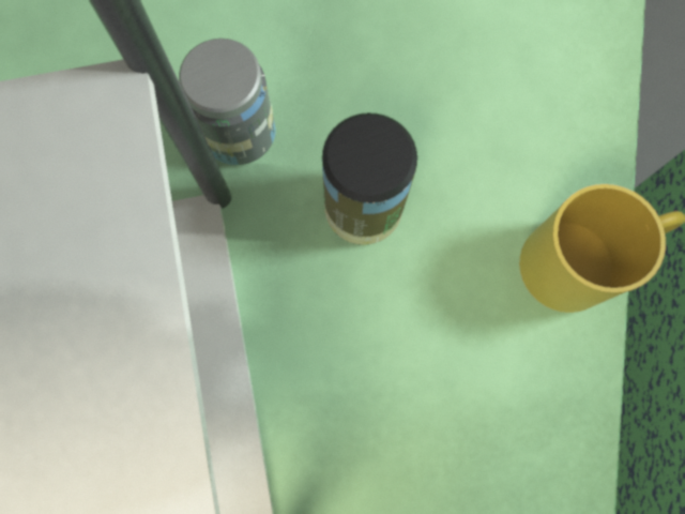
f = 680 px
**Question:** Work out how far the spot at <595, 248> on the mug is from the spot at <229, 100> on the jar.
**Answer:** 32.3 cm.

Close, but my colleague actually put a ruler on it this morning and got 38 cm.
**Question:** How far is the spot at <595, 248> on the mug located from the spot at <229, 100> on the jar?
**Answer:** 38 cm.

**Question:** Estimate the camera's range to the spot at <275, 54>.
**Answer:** 72.7 cm.

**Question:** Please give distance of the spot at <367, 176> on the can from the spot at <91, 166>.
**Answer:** 21.9 cm.

